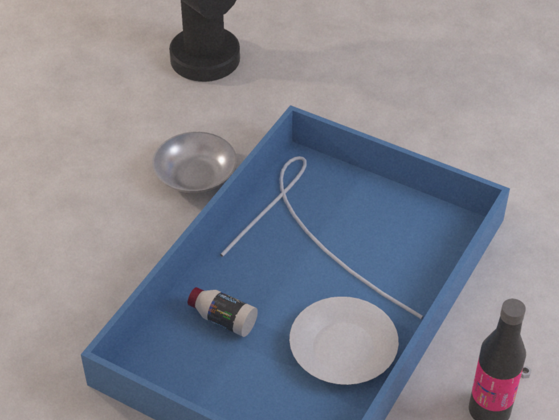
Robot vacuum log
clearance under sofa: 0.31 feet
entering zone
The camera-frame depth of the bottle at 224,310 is 6 feet.
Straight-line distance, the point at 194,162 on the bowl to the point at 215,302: 1 foot.
